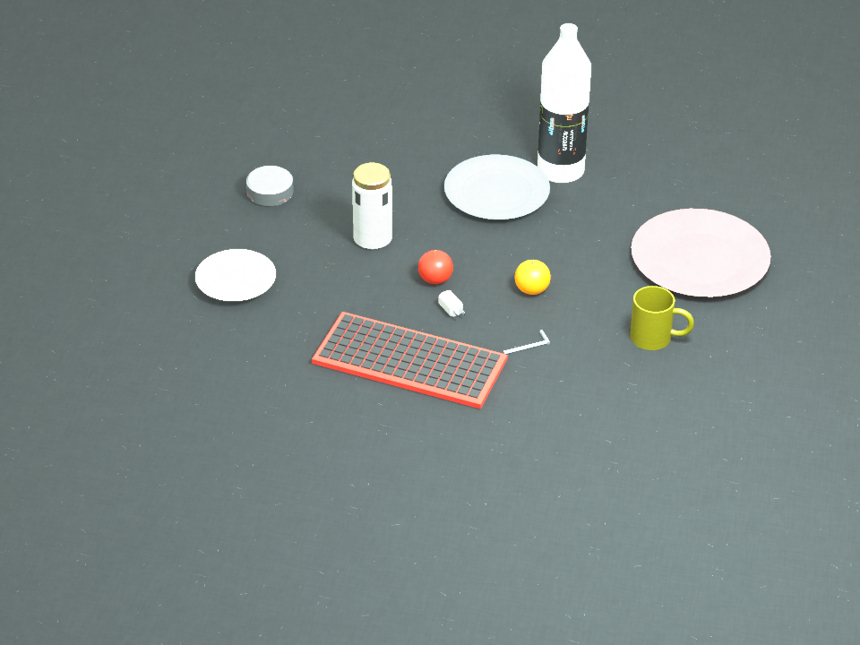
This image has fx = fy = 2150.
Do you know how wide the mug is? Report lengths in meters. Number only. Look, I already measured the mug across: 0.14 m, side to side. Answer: 0.14
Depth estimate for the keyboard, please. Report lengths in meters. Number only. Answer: 4.77
